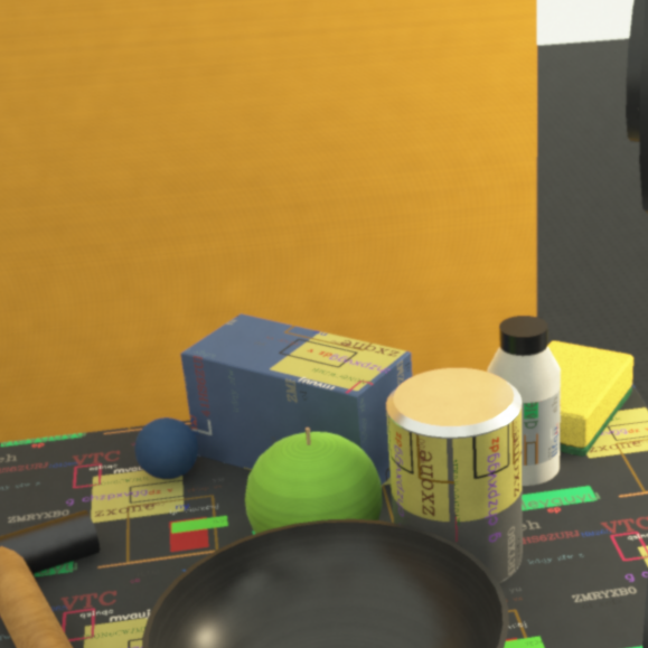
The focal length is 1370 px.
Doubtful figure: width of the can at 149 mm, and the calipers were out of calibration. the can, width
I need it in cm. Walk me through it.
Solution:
Depth: about 74.9 cm
Opposite edges: (391, 477), (522, 474)
Size in pixels = sqrt((522 - 391)^2 + (477 - 474)^2) = 131 px
Actual size = depth * size in pixels / focal length = 74.9 * 131 / 1370 = 7.2 cm
